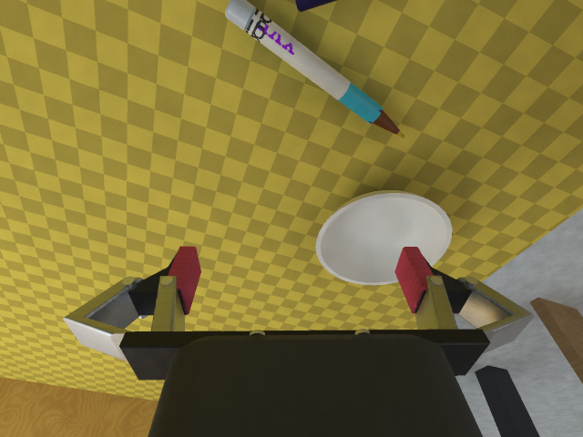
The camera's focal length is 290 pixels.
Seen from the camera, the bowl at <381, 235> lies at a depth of 213 millimeters.
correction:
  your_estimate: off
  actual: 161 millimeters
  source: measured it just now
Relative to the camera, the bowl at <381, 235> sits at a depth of 161 millimeters.
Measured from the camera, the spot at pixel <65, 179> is 147 millimeters away.
